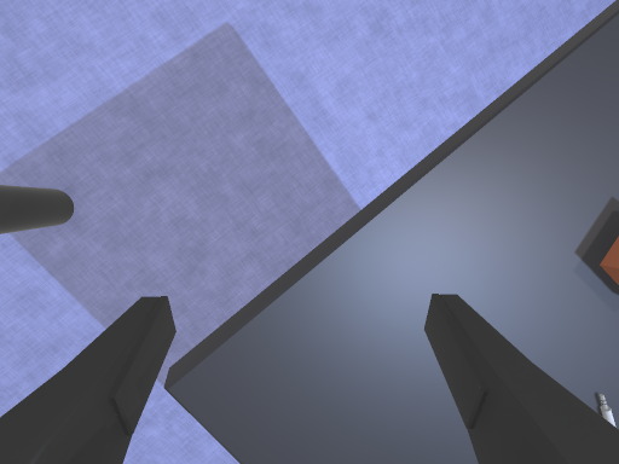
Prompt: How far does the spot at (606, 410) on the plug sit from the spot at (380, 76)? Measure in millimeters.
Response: 963mm

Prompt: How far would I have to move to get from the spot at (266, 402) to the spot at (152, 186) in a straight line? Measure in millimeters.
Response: 810mm

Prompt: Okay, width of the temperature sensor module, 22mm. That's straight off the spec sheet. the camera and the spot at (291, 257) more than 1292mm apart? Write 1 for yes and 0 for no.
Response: 0

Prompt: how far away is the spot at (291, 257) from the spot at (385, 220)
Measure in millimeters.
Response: 792mm

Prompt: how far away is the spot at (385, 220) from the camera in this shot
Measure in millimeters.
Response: 234mm

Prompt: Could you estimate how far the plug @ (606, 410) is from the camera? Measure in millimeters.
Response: 297mm

